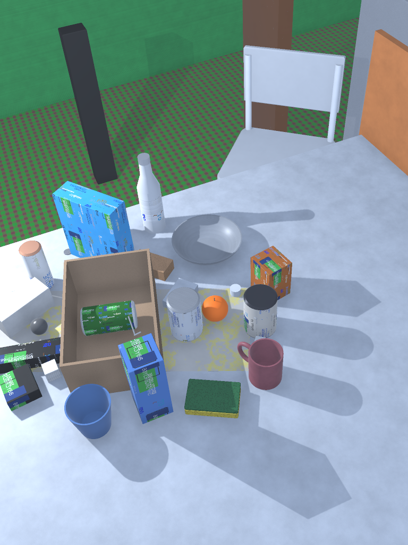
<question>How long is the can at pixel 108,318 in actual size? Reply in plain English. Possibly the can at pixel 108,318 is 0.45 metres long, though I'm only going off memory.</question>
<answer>About 0.12 metres, I think.</answer>
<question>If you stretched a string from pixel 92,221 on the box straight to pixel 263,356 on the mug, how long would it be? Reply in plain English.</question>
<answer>It's about 0.51 metres.</answer>
